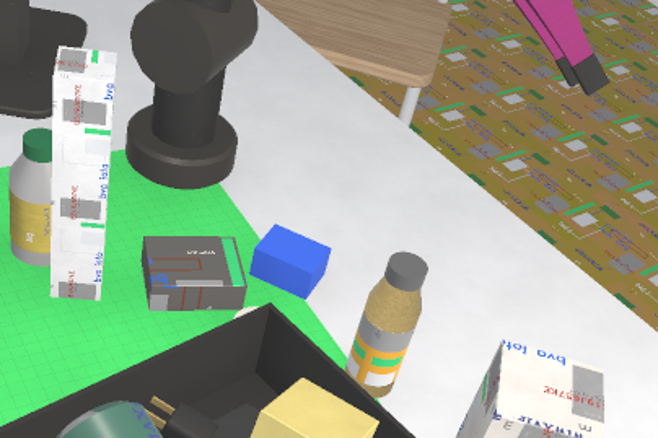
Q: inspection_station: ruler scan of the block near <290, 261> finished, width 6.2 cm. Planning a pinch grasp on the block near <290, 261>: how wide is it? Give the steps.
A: True size = 6.2 cm (given)
Answer: 6.2 cm
